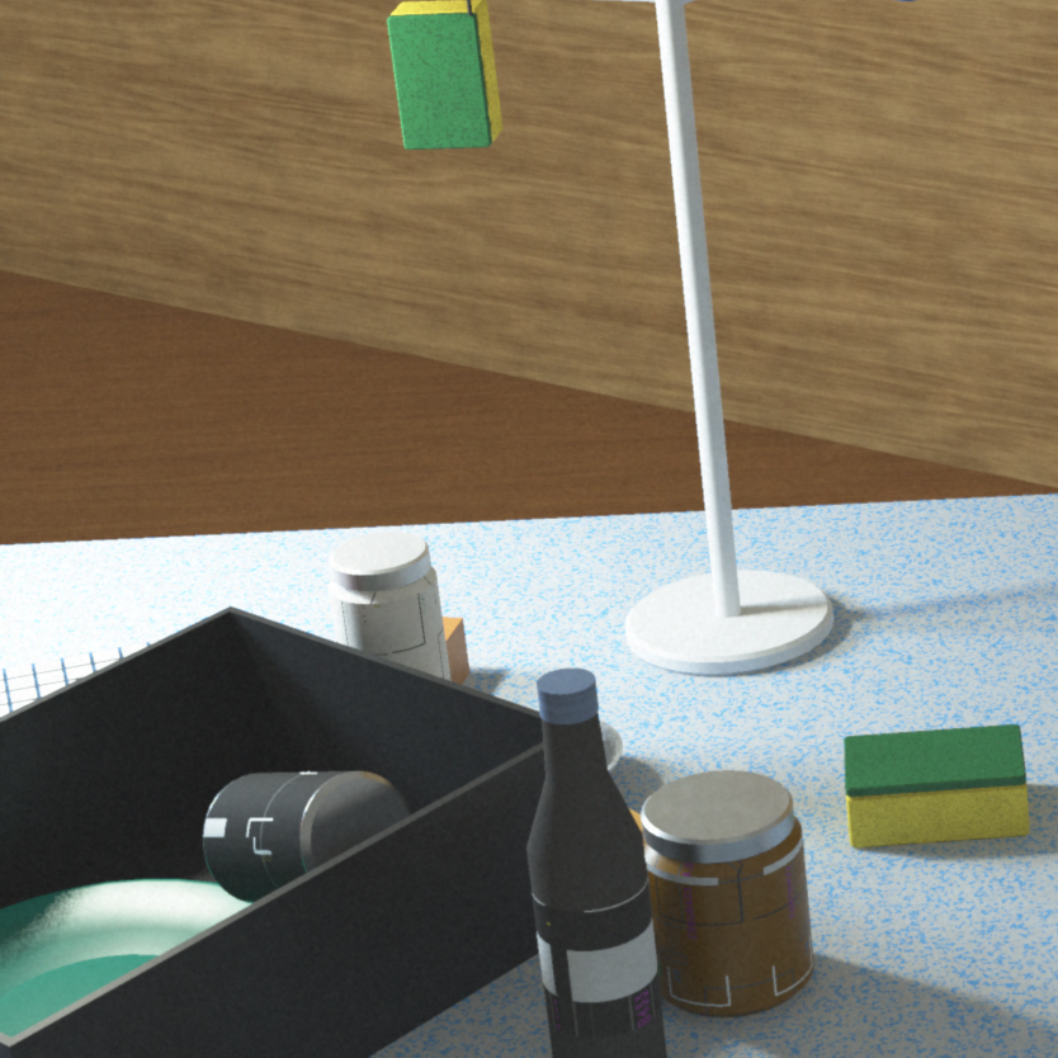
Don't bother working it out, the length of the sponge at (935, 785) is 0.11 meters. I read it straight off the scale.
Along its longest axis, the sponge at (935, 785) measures 0.11 meters.
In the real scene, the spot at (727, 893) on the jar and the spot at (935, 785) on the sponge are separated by 0.23 meters, point to point.
